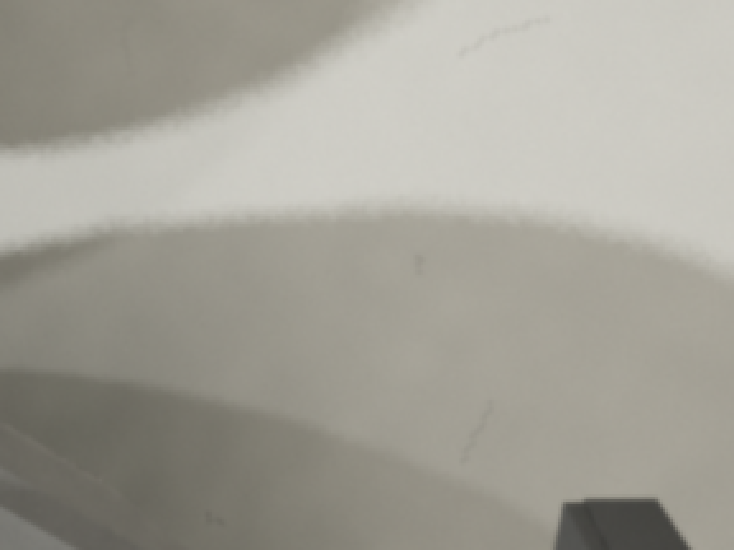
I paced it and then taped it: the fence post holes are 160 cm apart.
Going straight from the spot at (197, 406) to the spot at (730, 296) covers 5.8 cm.
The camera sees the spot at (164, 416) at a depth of 15.2 cm.
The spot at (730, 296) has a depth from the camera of 15.3 cm.
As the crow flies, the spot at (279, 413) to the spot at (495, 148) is 3.8 cm.
